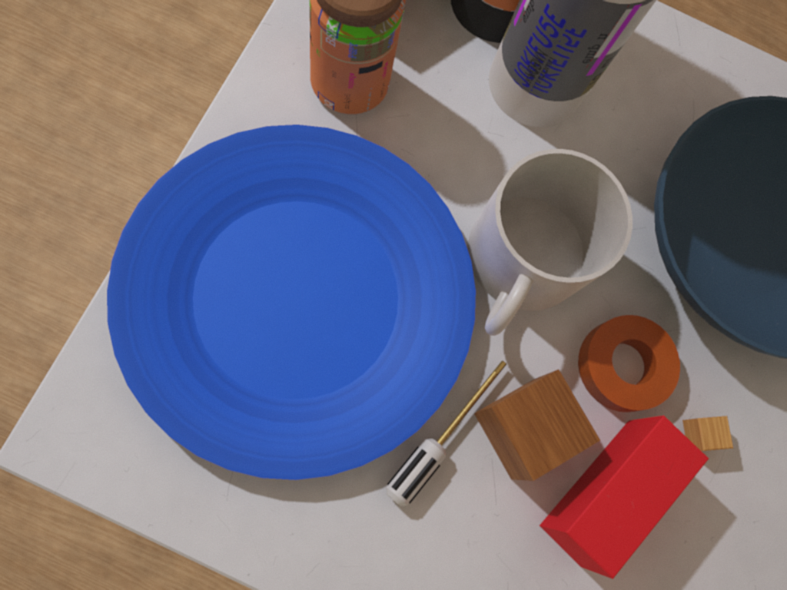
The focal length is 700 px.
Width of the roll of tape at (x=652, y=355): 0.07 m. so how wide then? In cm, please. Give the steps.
Physical size = 7.0 cm (from the question)
There's nothing to calculate: the width is 7.0 cm.
